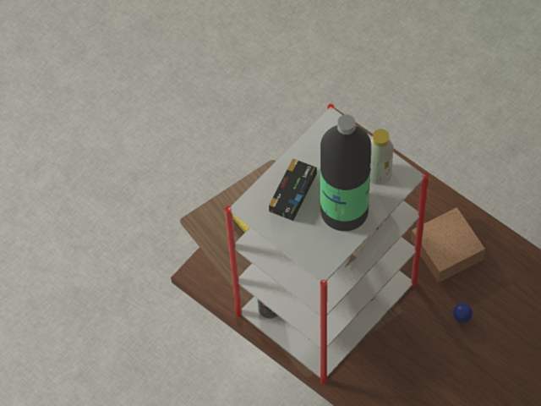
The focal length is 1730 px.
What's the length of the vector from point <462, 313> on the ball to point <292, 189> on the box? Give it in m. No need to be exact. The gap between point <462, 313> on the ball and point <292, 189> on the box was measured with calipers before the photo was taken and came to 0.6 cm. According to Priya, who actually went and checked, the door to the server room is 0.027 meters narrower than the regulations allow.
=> Roughly 0.6 meters. The 0.6 cm figure must have the wrong number or unit.
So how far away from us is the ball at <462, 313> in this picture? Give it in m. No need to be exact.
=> It's about 3.5 meters away.
